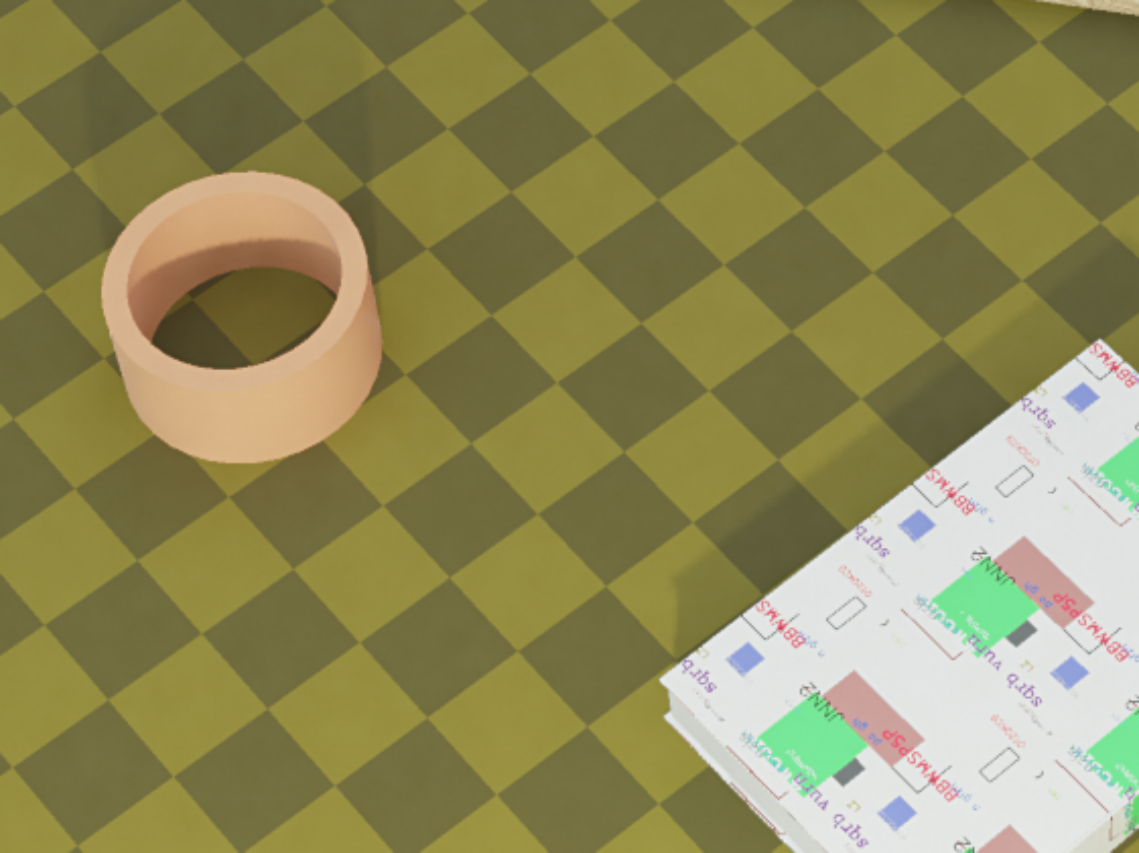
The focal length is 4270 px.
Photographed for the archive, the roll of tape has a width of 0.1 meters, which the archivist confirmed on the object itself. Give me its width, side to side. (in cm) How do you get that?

Physical size: about 10.0 cm (given)
Answer: 10.0 cm
